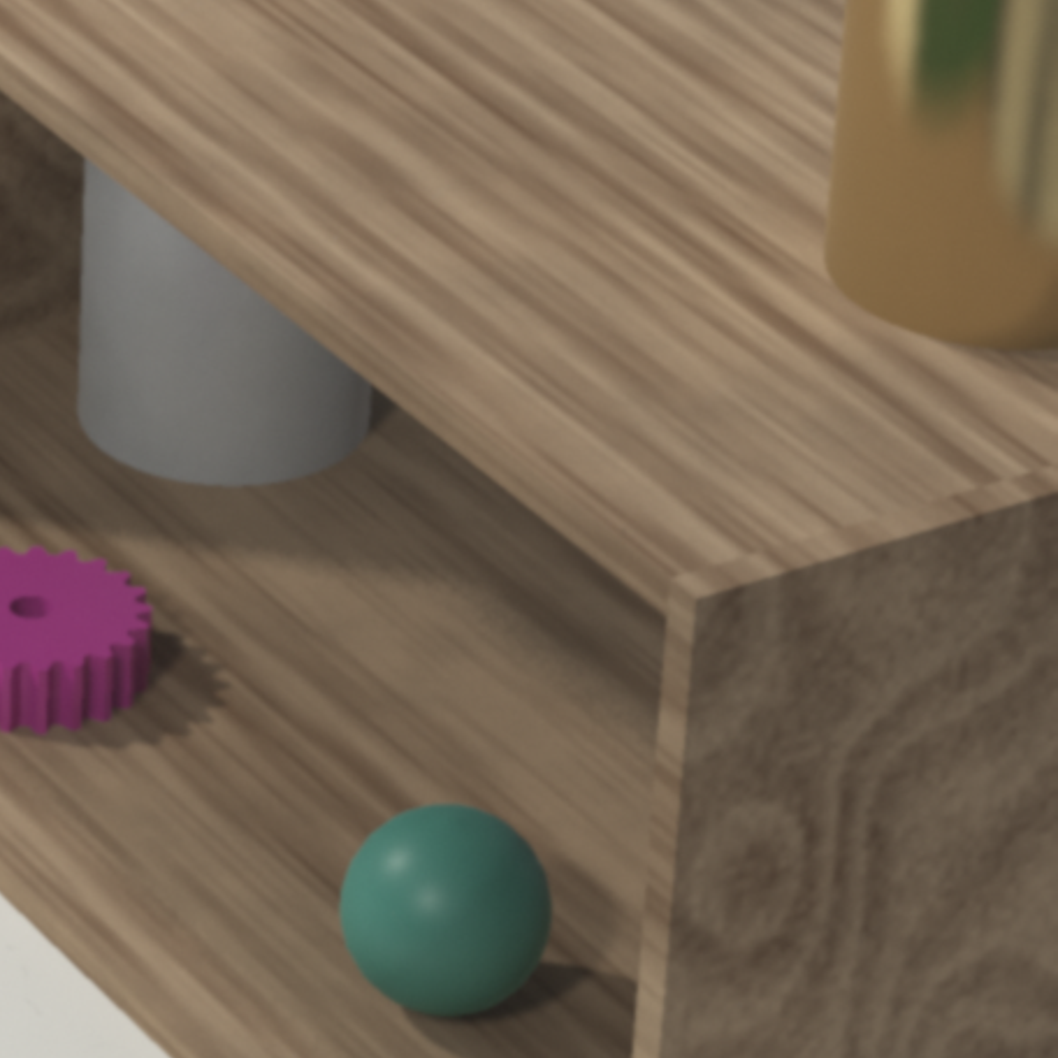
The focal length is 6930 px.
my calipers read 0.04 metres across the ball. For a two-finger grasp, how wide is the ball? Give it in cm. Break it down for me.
Real span = 4.0 cm (given)
No estimate is needed, so the answer is 4.0 cm.
